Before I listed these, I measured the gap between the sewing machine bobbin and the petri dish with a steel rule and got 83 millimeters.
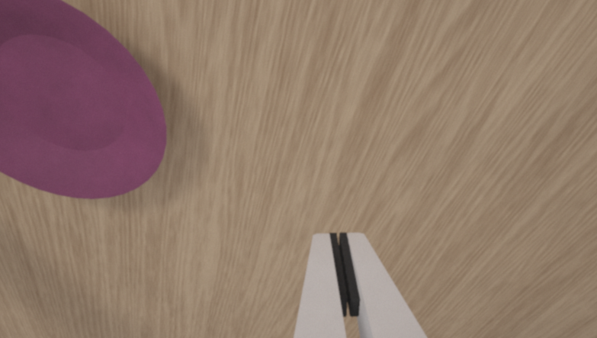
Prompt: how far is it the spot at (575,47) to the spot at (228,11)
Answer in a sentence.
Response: Taking depth into account, the spot at (575,47) and the spot at (228,11) are 227 millimeters apart.

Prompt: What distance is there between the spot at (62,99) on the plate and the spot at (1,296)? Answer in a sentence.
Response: The distance from the spot at (62,99) on the plate to the spot at (1,296) is 323 millimeters.

